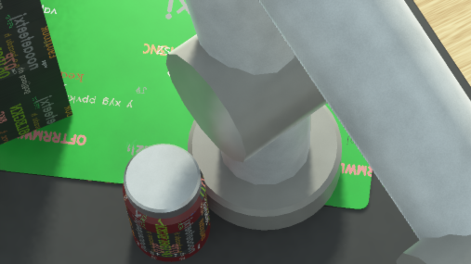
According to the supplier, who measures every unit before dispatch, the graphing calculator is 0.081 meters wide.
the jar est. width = 0.06 meters
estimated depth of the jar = 1.21 meters
